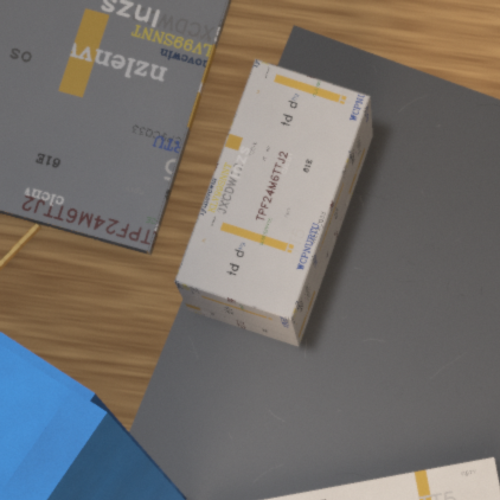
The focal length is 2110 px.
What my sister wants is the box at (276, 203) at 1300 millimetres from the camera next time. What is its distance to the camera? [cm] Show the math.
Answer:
Real span ≈ 13.7 cm
Opposite edges: (233, 323), (318, 79)
Span in the image = √((318 − 233)² + (323 − 79)²) = 258 px
Depth = focal length × real span / span in the image = 2110 × 13.7 / 258 = 112.0 cm
